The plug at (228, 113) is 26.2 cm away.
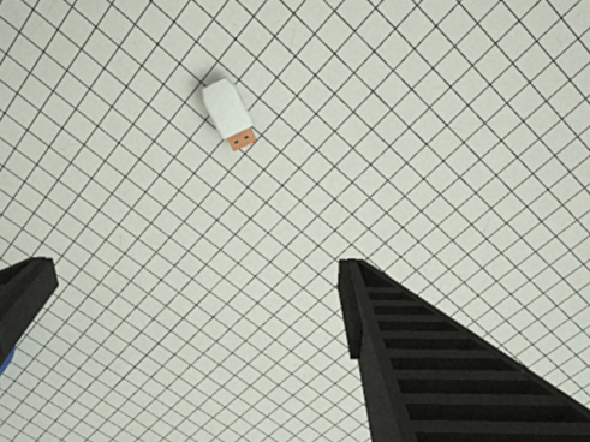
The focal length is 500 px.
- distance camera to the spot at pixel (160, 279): 31.5 cm
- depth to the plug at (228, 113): 26.2 cm
